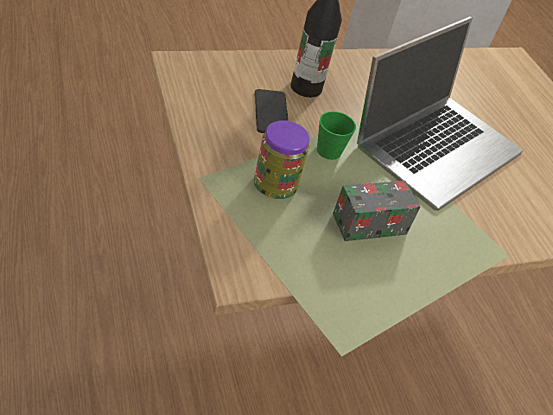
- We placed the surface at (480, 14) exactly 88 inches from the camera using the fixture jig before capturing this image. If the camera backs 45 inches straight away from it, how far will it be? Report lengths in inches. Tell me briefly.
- That would be 133 inches.
